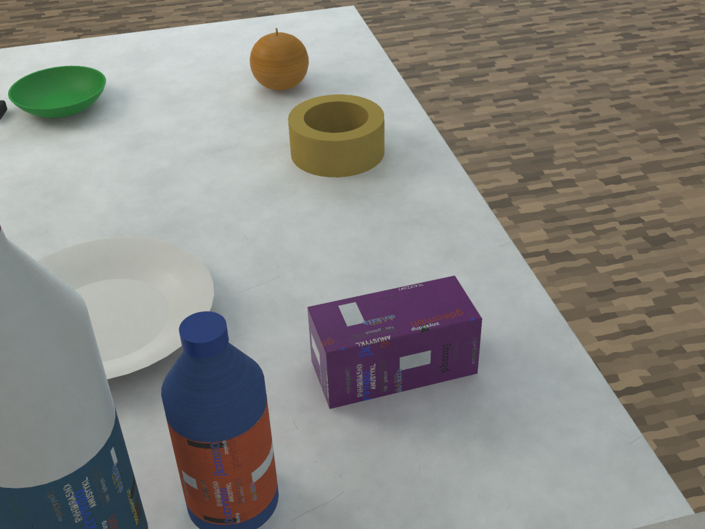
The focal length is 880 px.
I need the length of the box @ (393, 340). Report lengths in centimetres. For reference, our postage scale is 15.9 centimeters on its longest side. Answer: about 14.6 centimeters
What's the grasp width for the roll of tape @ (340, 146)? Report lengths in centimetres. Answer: about 10.8 centimeters
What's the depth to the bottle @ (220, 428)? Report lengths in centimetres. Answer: about 56.4 centimeters
